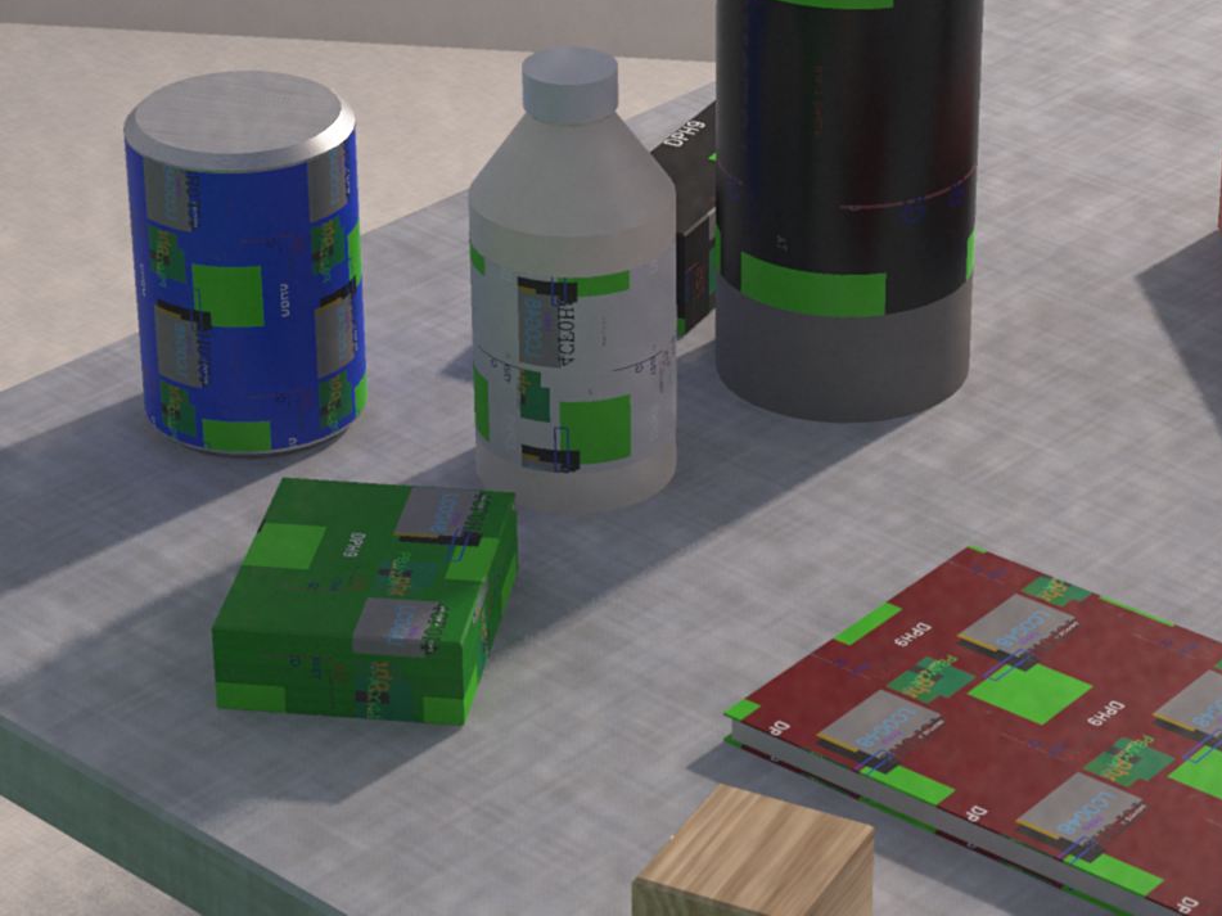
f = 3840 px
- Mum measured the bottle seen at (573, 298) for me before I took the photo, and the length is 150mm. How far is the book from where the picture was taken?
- approximately 1101mm
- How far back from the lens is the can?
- approximately 1225mm
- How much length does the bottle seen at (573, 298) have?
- 150mm
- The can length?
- approximately 127mm
